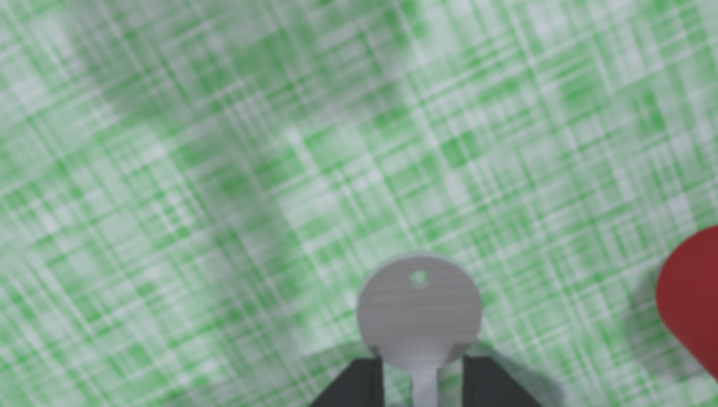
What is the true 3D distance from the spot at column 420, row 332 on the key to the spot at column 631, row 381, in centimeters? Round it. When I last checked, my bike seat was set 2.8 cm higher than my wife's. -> 5 cm
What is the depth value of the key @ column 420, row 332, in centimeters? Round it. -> Maybe 13 cm.
